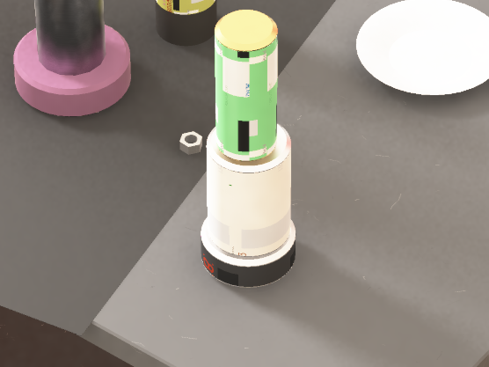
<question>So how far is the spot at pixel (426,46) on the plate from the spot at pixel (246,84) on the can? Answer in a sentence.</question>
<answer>Measured in 3D, the distance from the spot at pixel (426,46) on the plate to the spot at pixel (246,84) on the can is 43 cm.</answer>
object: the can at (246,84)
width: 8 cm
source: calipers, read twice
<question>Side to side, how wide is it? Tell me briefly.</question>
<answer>Edge to edge, the can at (246,84) spans 8 cm.</answer>
